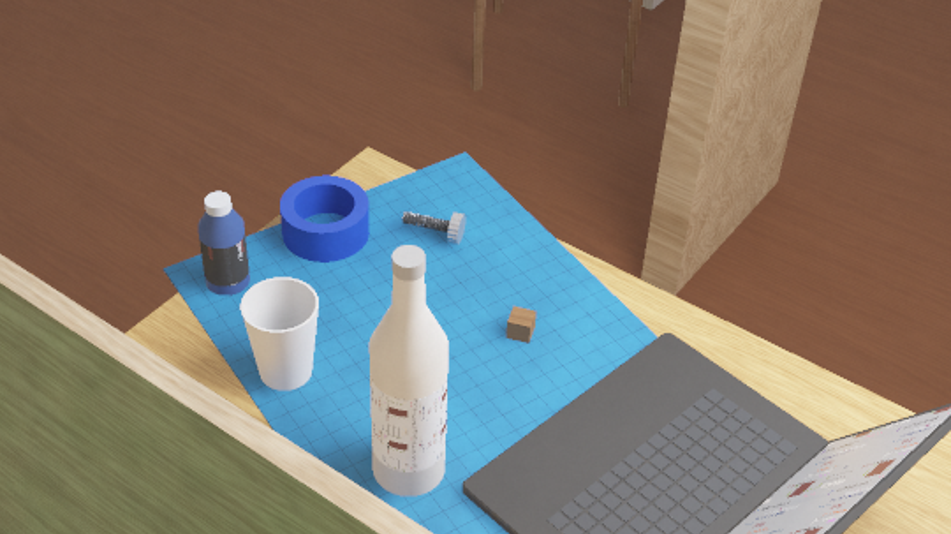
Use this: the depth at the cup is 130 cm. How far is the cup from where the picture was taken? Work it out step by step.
Distance = 130.0 cm (from the question)
No estimate is needed, so the answer is 130.0 cm.
